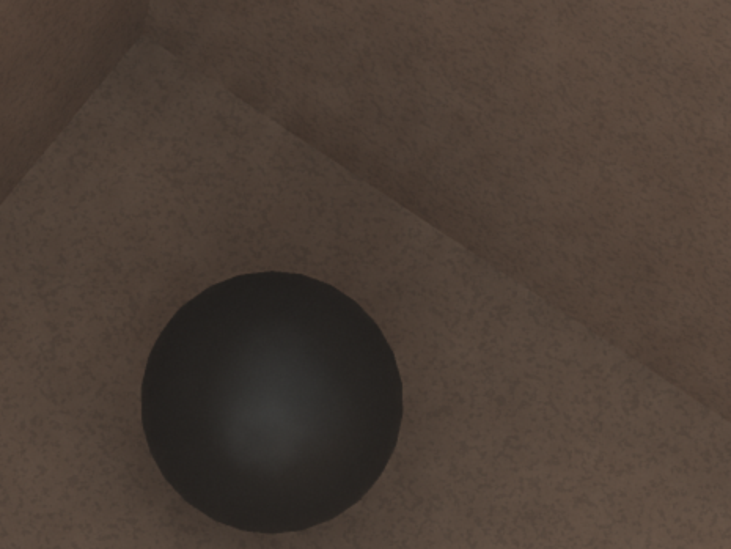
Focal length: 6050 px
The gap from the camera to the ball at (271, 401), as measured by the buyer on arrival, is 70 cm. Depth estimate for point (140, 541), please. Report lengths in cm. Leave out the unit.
72.2

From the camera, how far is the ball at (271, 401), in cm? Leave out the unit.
70

